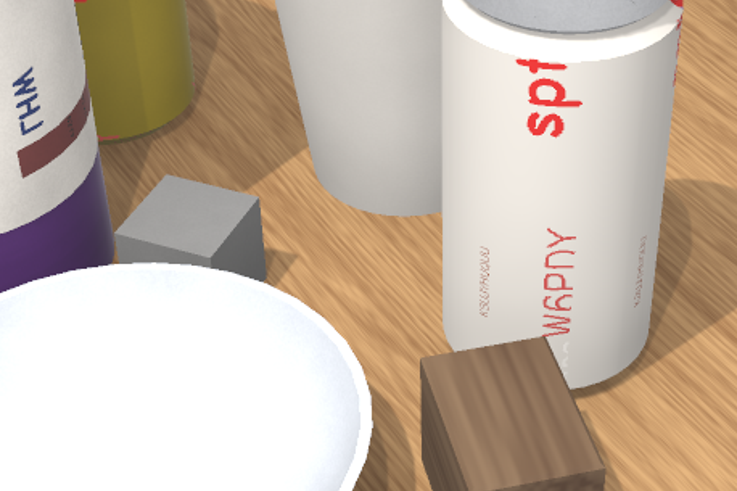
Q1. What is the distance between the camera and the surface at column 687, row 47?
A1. I'd say 62.3 centimetres.

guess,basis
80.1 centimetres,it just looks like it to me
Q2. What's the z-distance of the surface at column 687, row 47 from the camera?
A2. I'd estimate 62.3 centimetres.

